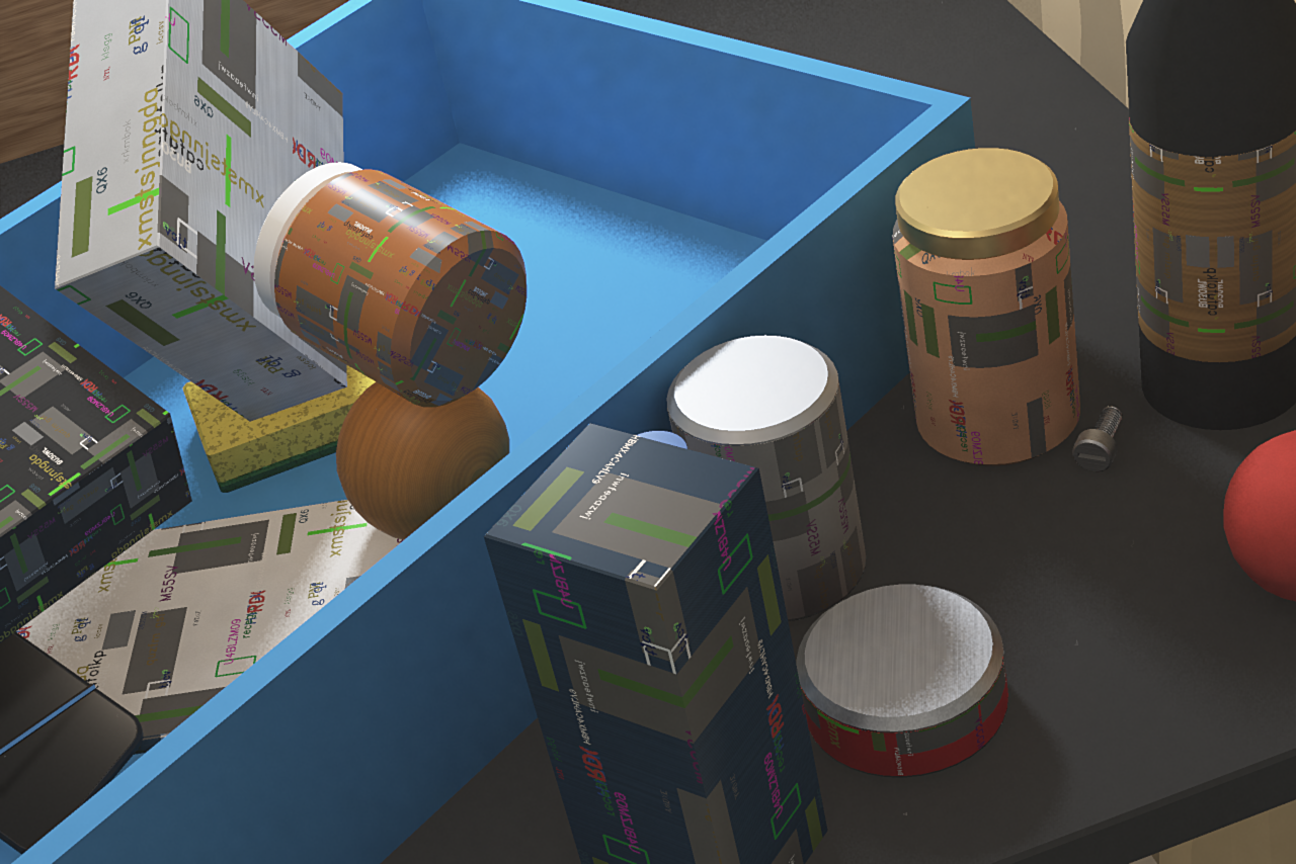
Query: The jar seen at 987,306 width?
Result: Around 0.077 metres.
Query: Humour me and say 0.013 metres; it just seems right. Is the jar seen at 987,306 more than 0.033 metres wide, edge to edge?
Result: Yes.
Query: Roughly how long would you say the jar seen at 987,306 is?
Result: Around 0.147 metres.
